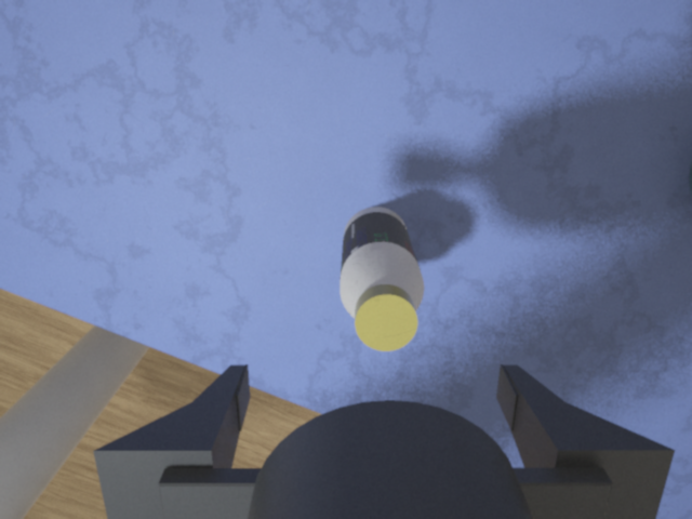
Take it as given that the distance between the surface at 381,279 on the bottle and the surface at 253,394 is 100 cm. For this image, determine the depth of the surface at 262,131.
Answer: 32.1 cm
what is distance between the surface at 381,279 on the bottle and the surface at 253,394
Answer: 100 cm
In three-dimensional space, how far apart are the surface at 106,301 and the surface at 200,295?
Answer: 6.4 cm
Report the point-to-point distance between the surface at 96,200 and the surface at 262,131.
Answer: 11.4 cm
